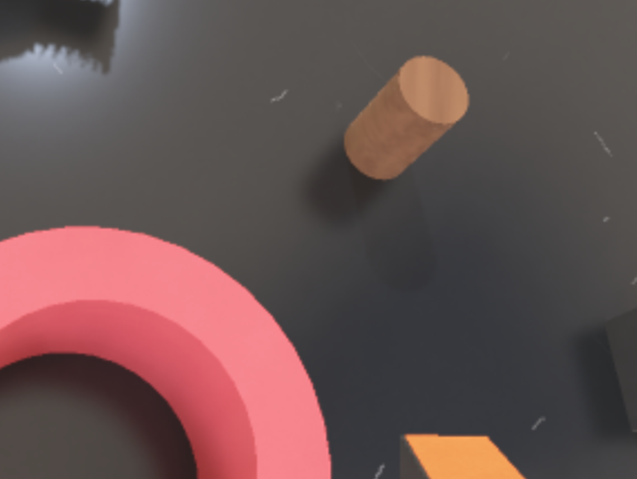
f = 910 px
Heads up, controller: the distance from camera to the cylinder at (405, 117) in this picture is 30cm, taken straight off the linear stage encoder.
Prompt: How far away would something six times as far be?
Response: 180cm

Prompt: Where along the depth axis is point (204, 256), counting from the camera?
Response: roughly 29.3cm

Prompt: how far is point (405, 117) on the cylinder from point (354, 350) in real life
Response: roughly 7.8cm

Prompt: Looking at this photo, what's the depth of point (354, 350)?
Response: roughly 30.3cm

